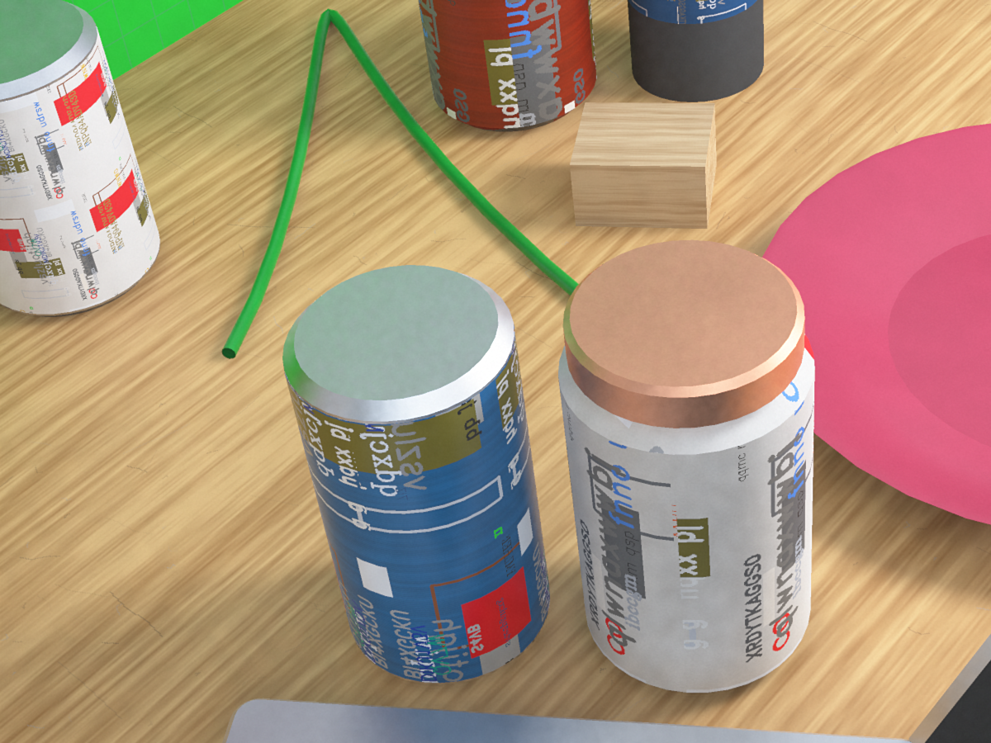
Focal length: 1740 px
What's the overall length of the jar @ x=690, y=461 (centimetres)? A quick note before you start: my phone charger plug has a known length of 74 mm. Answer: 13.8
